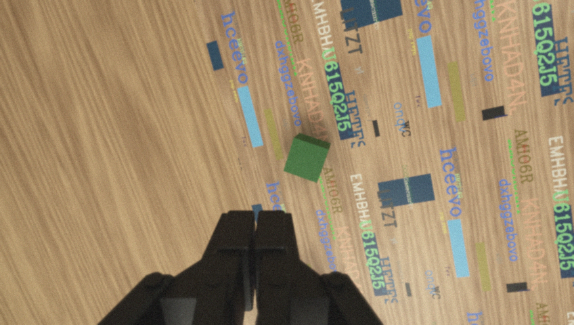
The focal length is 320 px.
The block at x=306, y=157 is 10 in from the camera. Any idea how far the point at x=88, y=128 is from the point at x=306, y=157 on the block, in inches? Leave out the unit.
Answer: 8.9
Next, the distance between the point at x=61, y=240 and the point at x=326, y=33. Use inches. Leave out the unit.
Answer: 14
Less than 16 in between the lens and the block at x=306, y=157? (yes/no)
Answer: yes
